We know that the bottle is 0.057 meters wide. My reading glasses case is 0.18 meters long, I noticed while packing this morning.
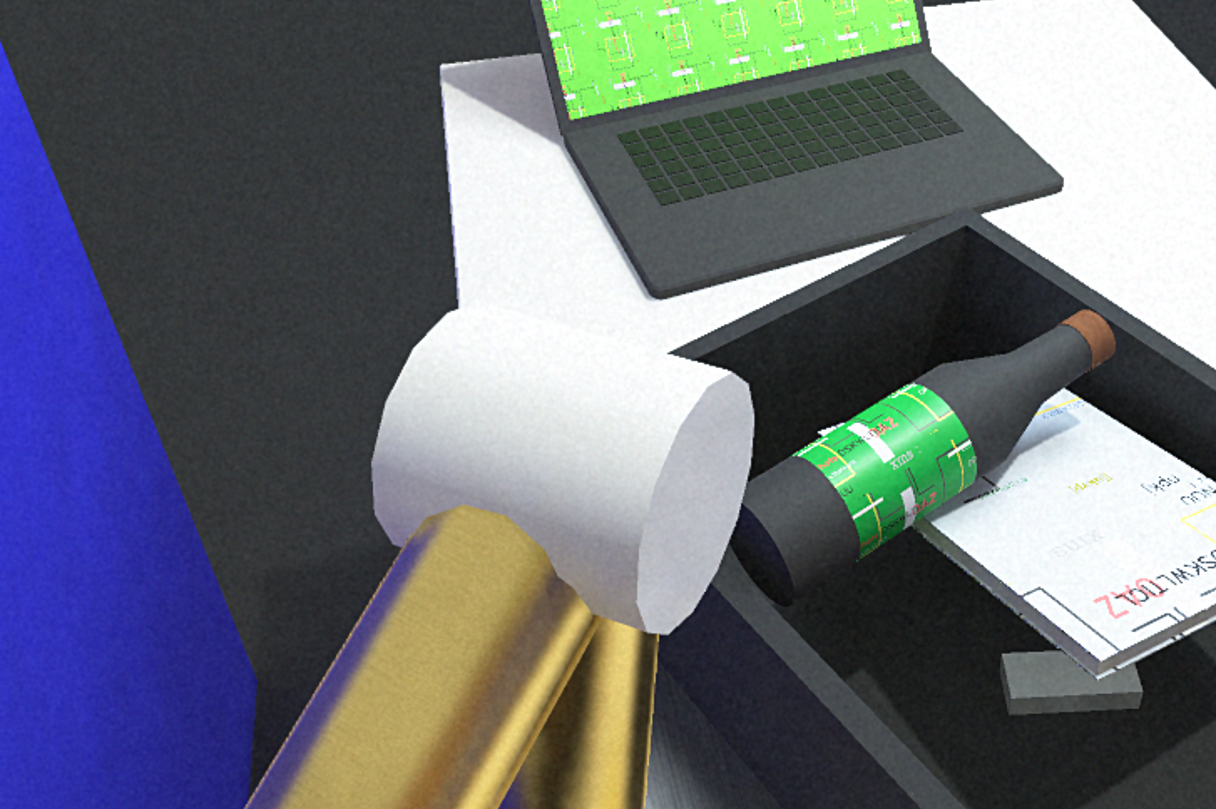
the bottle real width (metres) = 0.057
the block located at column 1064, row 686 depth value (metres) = 0.715
